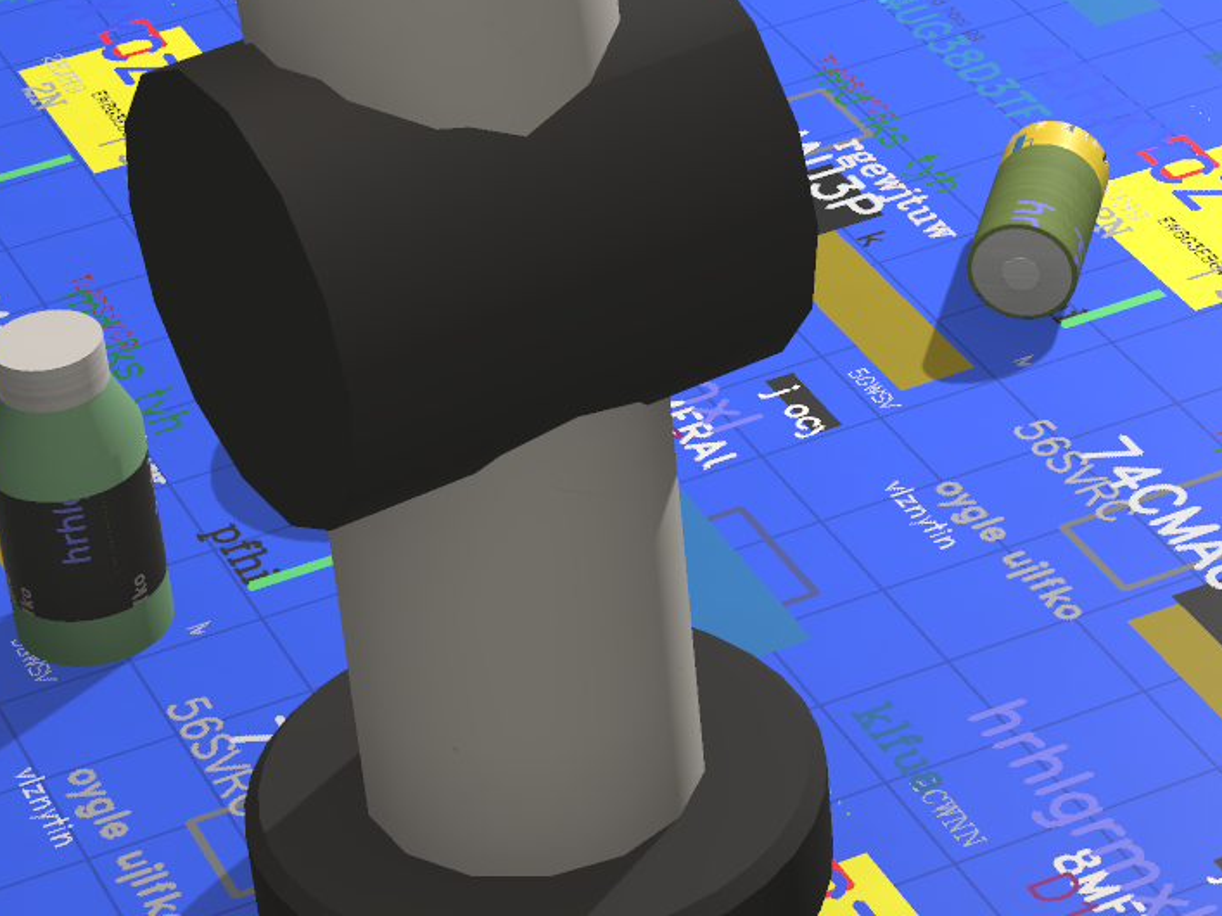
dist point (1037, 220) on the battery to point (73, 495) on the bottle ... 1 ft
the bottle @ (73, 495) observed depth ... 4 ft
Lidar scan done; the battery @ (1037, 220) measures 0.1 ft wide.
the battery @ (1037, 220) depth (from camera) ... 4.1 ft
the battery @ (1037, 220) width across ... 0.1 ft
